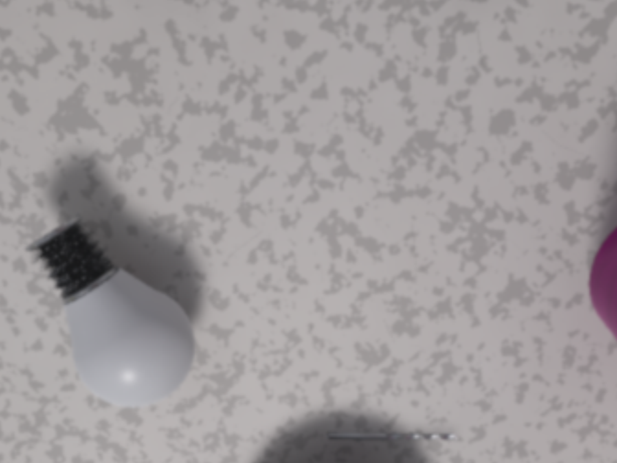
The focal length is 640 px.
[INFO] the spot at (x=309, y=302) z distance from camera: 27.9 cm.
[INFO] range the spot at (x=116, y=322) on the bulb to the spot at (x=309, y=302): 8.6 cm.
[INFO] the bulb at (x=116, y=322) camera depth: 23.3 cm.
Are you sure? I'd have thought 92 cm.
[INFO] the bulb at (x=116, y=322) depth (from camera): 23.3 cm.
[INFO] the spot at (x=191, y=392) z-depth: 28.6 cm.
